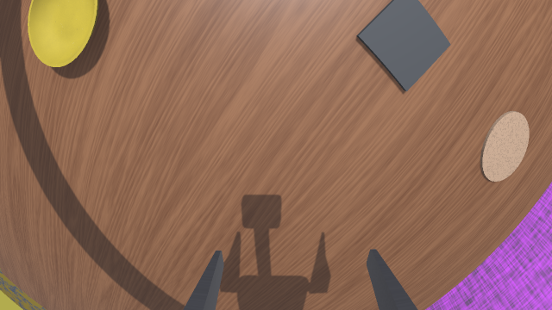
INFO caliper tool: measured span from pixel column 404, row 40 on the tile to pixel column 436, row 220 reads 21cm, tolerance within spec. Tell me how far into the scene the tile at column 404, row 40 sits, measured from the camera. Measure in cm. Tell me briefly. The camera is 17.9 centimetres from the tile at column 404, row 40.
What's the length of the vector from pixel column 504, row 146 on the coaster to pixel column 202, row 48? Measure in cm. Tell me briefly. 33.2 centimetres
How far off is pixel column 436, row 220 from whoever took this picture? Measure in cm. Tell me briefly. Depth: 26.3 centimetres.
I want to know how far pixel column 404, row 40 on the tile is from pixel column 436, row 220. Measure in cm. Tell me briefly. It comes to 21 centimetres.
